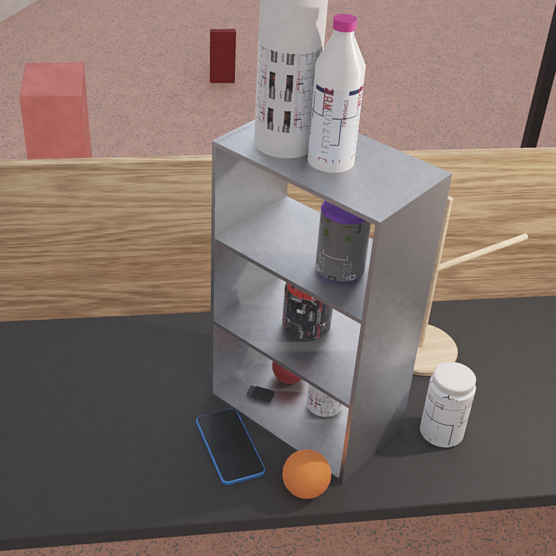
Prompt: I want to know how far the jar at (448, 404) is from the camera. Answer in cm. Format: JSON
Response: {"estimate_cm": 145.7}

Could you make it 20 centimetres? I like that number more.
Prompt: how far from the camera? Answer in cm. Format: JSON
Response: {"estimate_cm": 145.7}

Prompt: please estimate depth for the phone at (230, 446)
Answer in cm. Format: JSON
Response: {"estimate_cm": 148.9}

